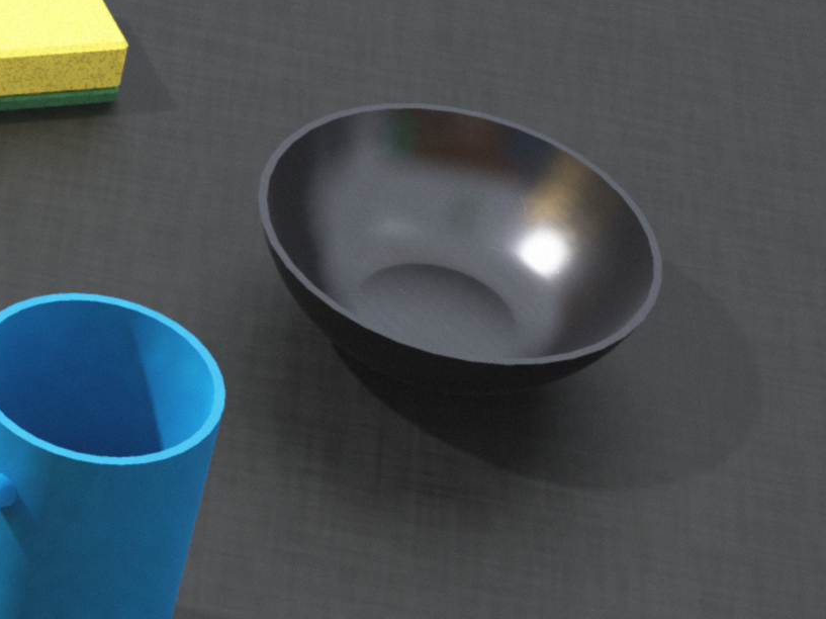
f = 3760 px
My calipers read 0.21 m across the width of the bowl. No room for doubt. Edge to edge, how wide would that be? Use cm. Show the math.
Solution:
True size ≈ 21.0 cm, as given
Answer: 21.0 cm
